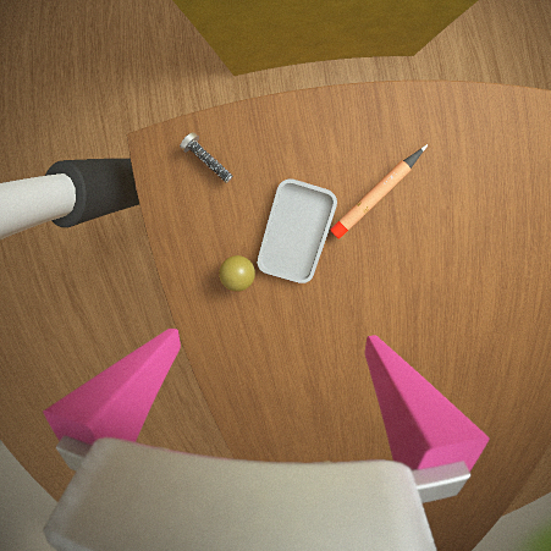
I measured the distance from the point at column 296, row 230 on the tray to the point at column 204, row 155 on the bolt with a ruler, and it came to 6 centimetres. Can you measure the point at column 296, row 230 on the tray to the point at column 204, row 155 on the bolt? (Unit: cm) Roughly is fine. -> It comes to 6 centimetres.
